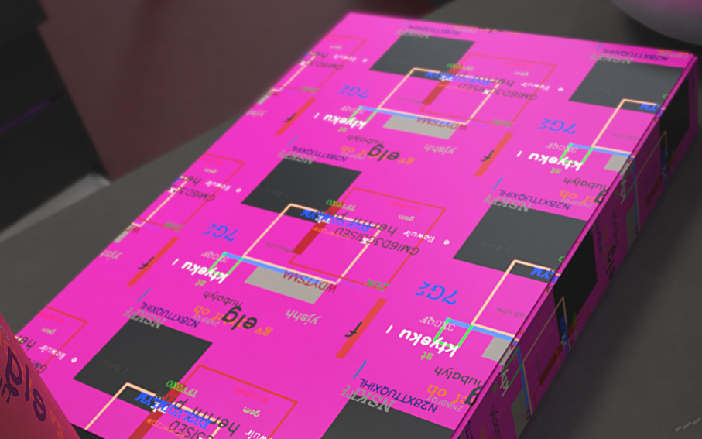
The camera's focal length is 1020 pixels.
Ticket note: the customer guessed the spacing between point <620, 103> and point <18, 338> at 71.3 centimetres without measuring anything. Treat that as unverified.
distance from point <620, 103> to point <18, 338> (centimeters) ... 17.5
